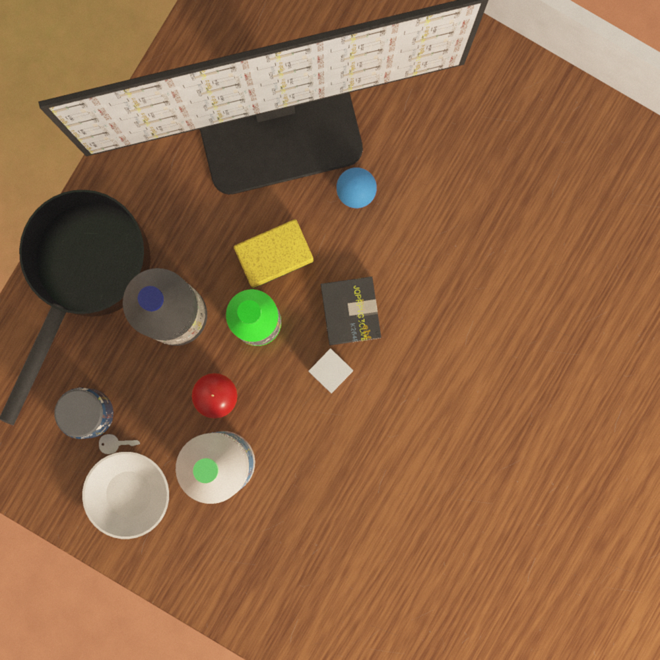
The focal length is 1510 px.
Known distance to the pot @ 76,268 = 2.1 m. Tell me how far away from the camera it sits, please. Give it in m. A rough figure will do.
2.1
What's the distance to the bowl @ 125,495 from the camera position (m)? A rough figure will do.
2.1
